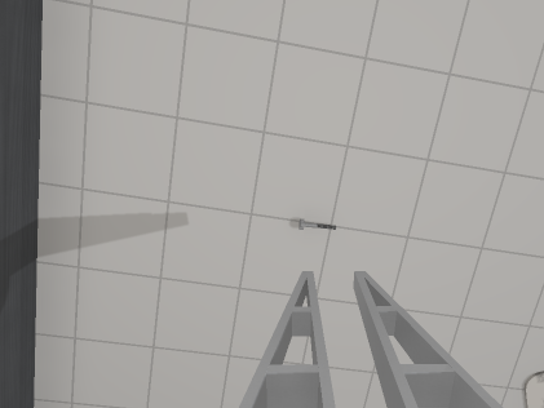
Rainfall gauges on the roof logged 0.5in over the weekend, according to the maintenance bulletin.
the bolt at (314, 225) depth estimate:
10in
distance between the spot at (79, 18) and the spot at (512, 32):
10in
